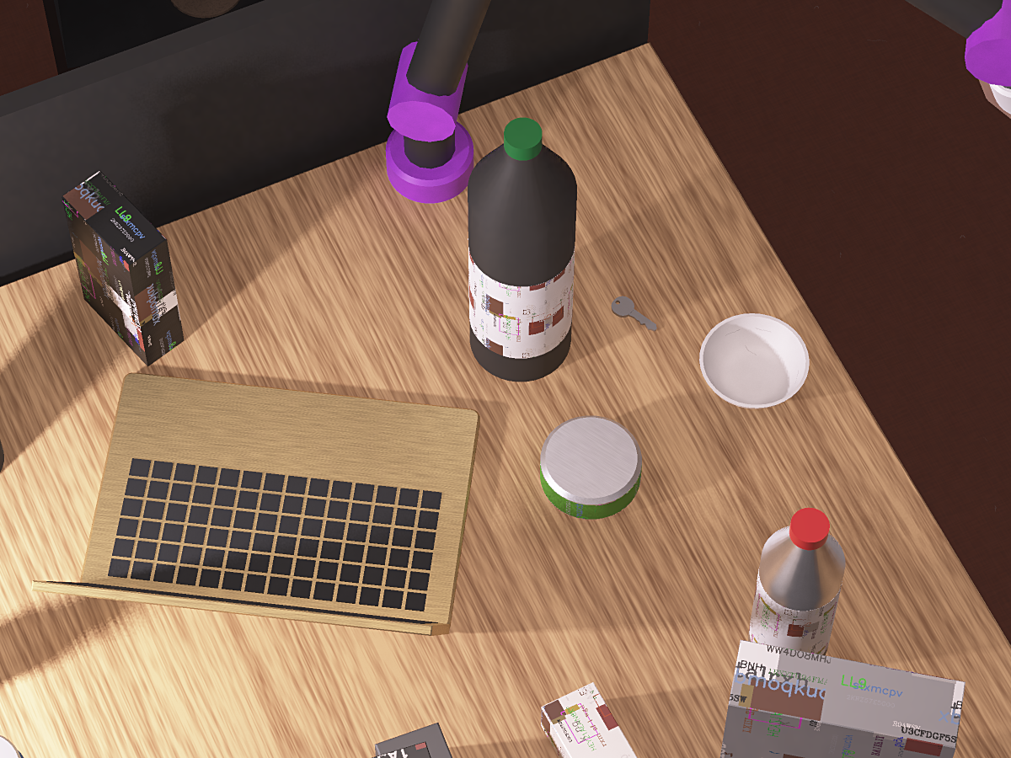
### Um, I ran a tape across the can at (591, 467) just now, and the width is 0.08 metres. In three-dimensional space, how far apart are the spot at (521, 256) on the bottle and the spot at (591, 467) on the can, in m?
0.19 metres

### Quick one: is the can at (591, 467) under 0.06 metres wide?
nope

